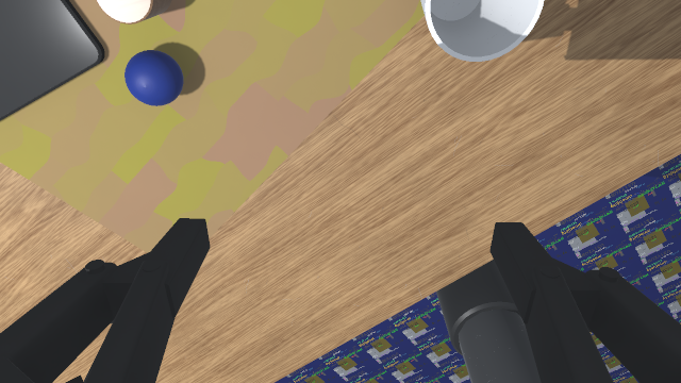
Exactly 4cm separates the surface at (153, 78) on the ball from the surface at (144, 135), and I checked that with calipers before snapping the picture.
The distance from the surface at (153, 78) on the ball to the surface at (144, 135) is 4cm.
